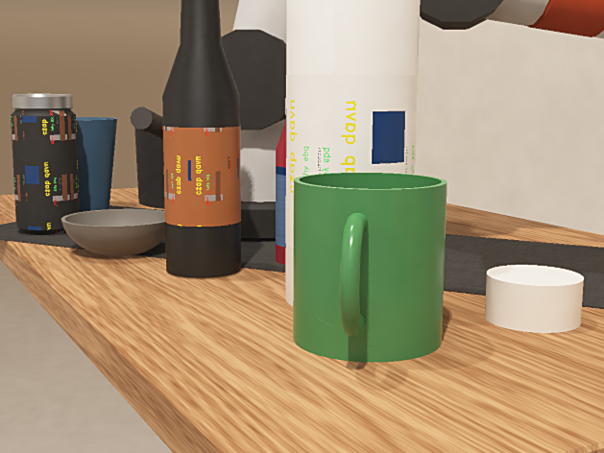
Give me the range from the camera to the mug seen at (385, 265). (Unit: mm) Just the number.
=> 452
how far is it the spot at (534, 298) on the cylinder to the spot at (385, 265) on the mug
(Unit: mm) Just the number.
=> 117
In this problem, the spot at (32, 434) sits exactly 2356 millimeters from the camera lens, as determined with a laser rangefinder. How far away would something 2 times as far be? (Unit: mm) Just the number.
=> 4712
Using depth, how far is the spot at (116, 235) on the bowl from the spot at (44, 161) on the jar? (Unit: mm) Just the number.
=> 159
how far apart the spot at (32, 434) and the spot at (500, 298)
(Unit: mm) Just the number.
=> 2095
